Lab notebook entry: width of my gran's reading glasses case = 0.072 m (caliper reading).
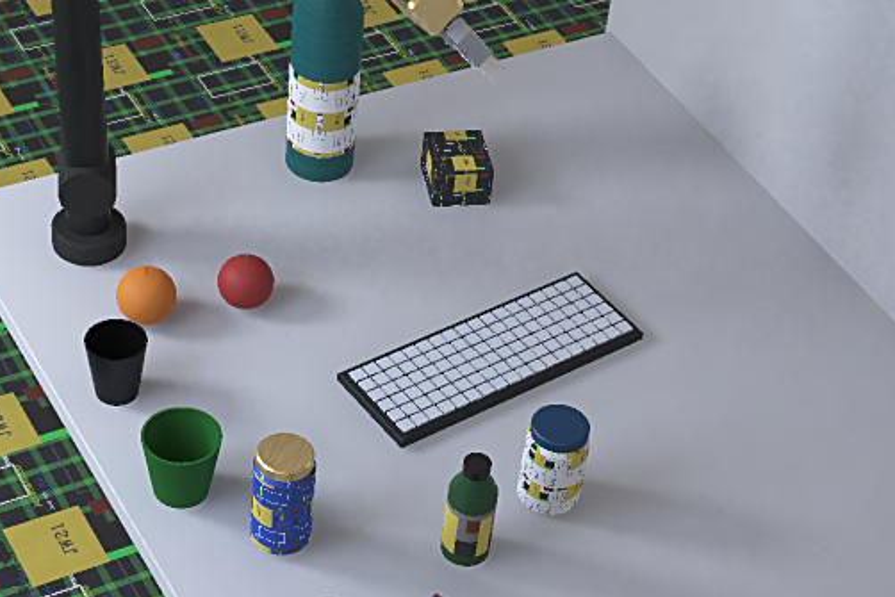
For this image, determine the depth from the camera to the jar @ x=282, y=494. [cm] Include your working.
Physical size ≈ 6.3 cm
Opposite edges: (251, 492), (312, 494)
Size in pixels = √((312 - 251)² + (494 - 492)²) = 61 px
Focal length ≈ 2140 px
Distance from the camera = focal length · physical size / size in pixels = 2140 · 6.3 / 61 = 221.0 cm
